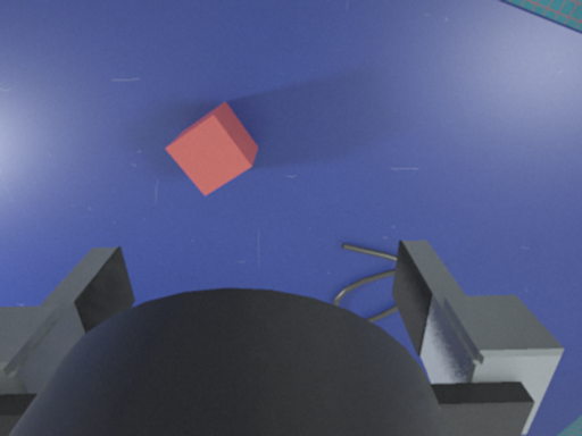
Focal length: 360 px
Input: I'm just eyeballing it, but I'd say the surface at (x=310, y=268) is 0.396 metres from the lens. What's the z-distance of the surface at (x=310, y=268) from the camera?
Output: Approximately 0.37 metres
